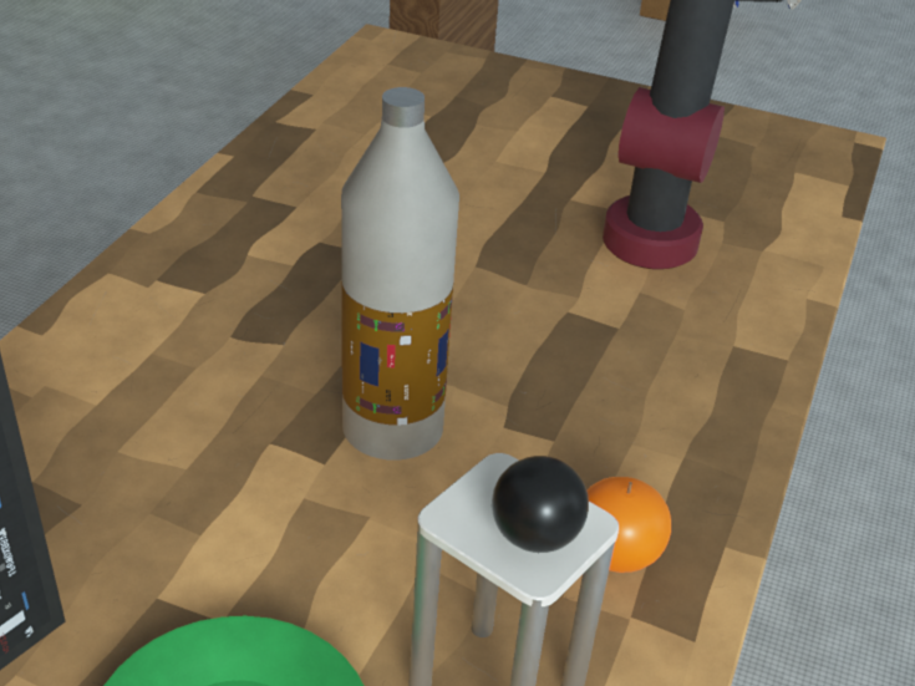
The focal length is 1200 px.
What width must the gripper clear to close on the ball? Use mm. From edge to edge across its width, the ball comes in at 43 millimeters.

43 millimeters.

